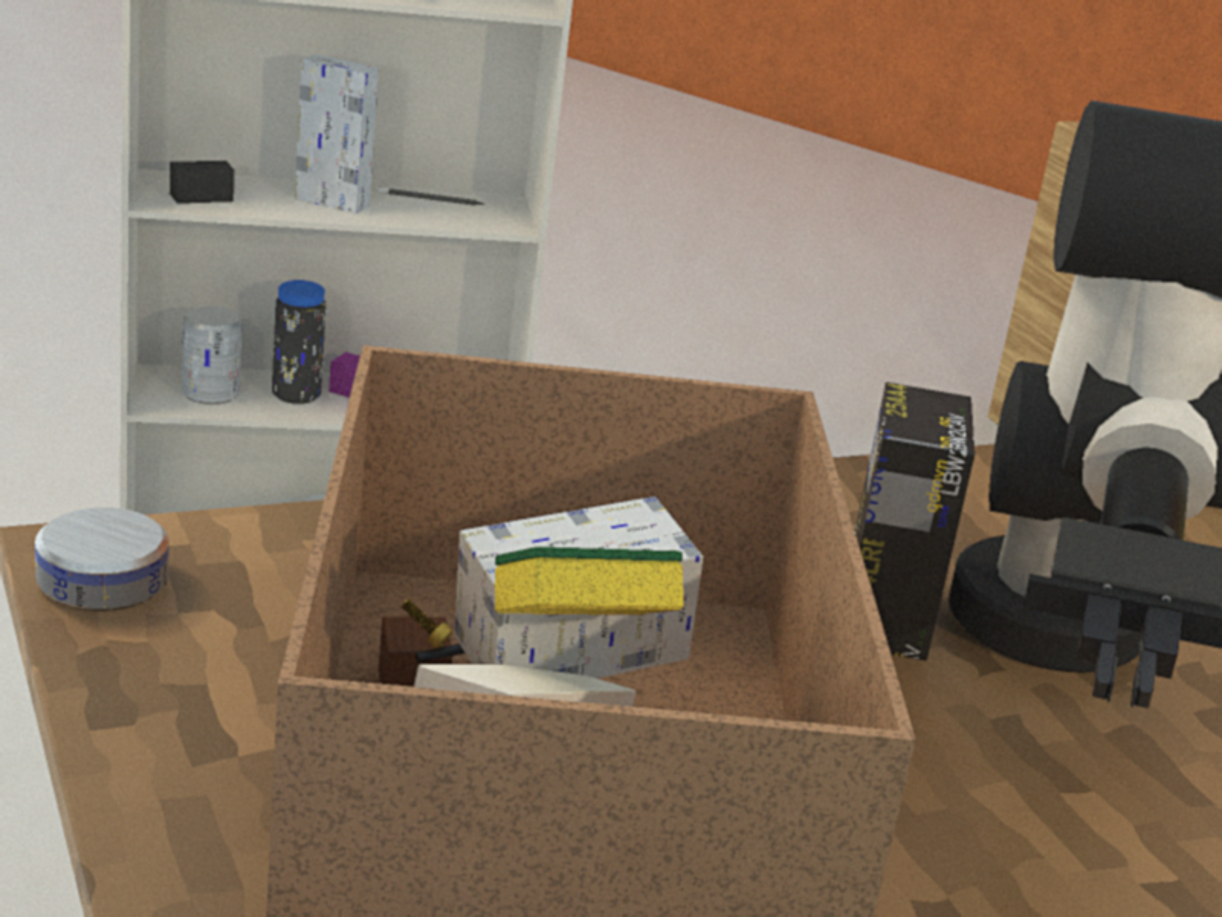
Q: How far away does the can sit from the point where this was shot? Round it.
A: ~118 centimetres
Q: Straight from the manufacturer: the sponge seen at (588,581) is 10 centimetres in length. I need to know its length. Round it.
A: 10 centimetres
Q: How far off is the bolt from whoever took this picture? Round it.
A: ~110 centimetres
